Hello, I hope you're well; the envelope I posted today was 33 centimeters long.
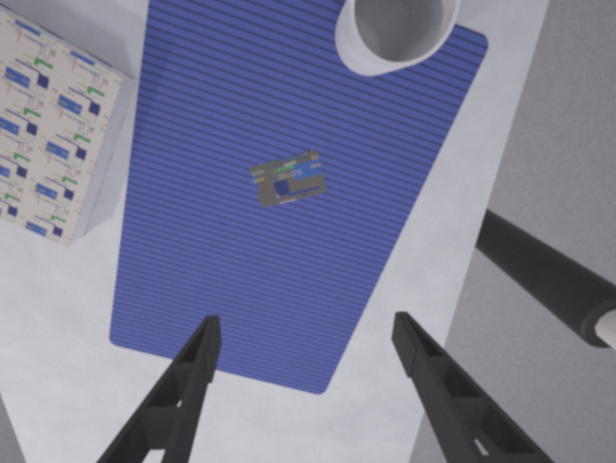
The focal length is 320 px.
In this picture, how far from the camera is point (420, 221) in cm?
About 42.4 centimeters

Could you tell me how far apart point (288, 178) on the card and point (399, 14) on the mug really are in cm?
About 20.7 centimeters

